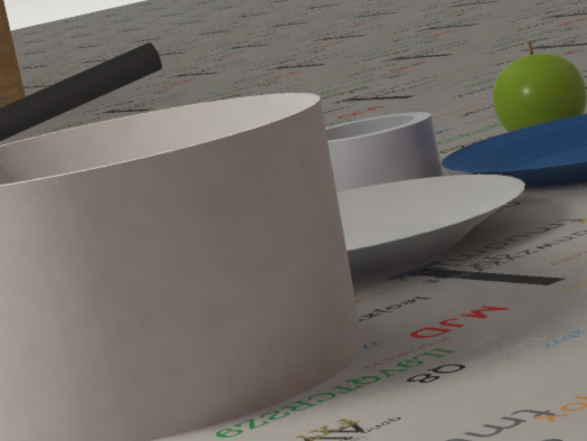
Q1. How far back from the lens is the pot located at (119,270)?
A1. 30.1 inches

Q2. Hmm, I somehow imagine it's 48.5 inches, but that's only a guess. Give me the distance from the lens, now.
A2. 30.1 inches

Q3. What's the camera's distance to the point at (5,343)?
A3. 30.8 inches

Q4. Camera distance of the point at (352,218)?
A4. 45.5 inches

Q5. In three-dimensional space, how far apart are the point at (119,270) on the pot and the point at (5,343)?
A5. 2.4 inches

